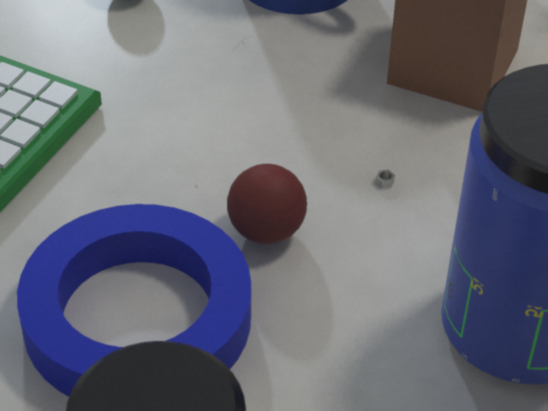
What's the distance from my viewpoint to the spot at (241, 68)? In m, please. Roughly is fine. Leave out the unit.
0.79
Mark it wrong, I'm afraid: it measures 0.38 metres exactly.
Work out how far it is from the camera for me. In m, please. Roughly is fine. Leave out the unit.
0.38
